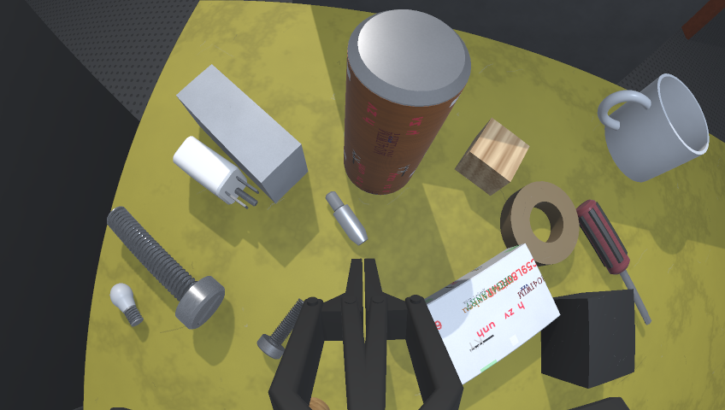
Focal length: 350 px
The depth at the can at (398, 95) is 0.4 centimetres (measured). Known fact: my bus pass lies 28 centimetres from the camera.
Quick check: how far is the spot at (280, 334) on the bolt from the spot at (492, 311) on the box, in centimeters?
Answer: 13.9 centimetres
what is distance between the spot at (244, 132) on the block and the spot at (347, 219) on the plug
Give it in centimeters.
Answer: 8.9 centimetres
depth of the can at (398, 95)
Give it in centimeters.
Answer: About 12.7 centimetres, going by the photo. Is 0.4 centimetres a typo?
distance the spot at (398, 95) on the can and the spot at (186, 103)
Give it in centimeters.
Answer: 16 centimetres
